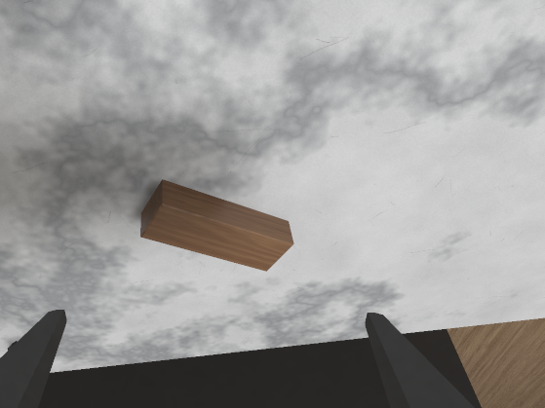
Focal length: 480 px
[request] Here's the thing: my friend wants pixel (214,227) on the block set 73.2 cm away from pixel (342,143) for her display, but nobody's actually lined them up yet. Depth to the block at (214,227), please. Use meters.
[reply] 0.236 metres
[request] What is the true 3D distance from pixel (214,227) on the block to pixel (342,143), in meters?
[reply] 0.074 metres
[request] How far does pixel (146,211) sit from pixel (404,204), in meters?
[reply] 0.141 metres
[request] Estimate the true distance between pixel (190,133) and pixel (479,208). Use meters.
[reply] 0.174 metres
